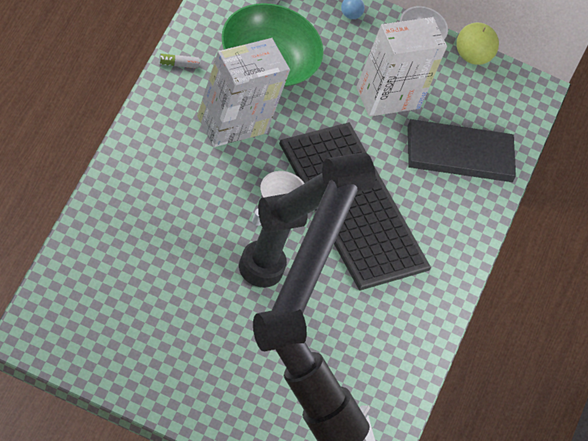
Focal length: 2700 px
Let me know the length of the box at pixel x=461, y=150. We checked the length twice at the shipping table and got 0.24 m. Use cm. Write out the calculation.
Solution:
Physical size = 24.0 cm, as given
Answer: 24.0 cm
